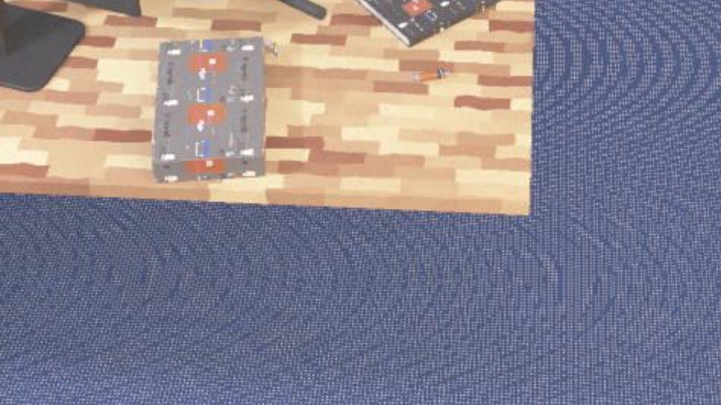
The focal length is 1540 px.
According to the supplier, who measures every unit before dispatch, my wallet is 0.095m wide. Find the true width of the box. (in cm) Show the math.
Depth ≈ 227.8 cm
Edges: (155, 109), (264, 109)
Size in the image = 264 - 155 = 109 px
Actual size = depth · size in the image / focal length = 227.8 · 109 / 1540 = 16.1 cm
